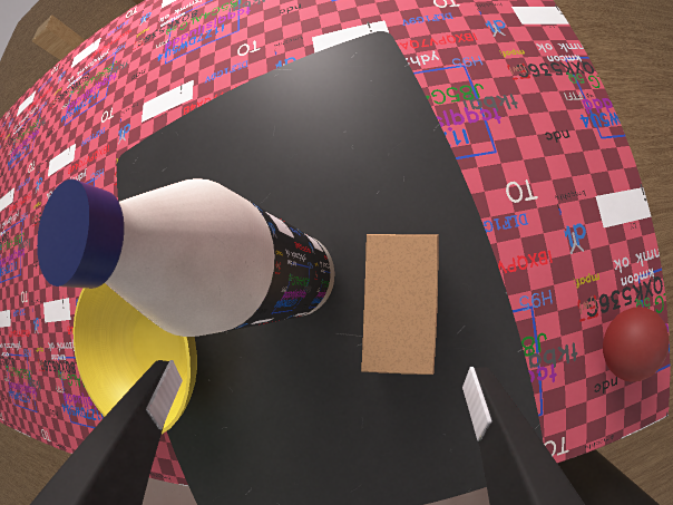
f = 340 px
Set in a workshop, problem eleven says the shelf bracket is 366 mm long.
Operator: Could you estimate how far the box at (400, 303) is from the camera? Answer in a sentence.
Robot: The camera sees the box at (400, 303) at a depth of 182 mm.
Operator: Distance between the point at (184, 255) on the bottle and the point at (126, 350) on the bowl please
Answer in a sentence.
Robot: The 3D distance between the point at (184, 255) on the bottle and the point at (126, 350) on the bowl comes to 270 mm.
